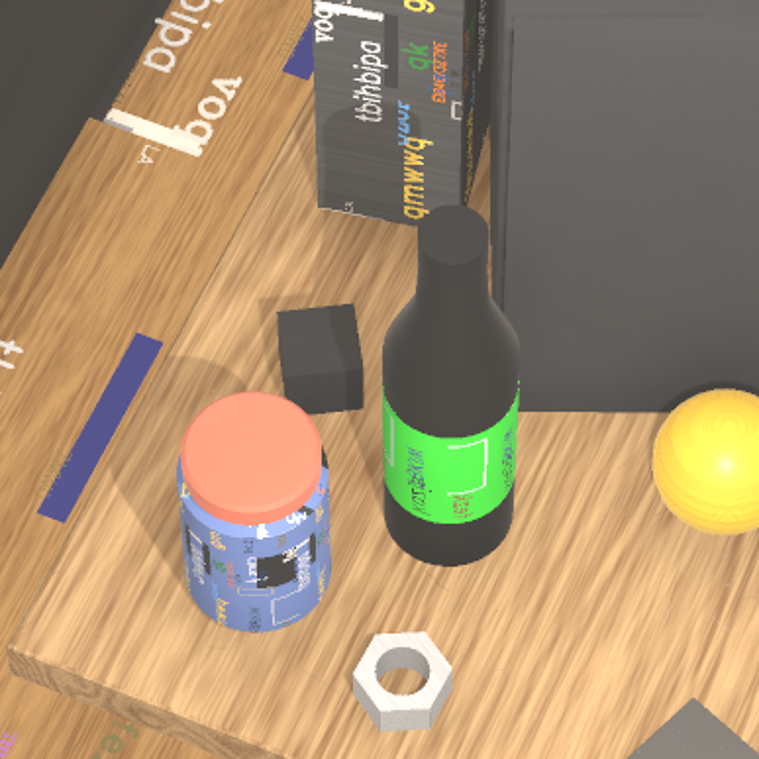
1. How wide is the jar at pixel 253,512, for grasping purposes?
Around 6 centimetres across.
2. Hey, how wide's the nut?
I'd say 4 centimetres.
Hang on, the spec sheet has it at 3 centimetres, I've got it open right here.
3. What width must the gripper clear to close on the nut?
3 centimetres wide.
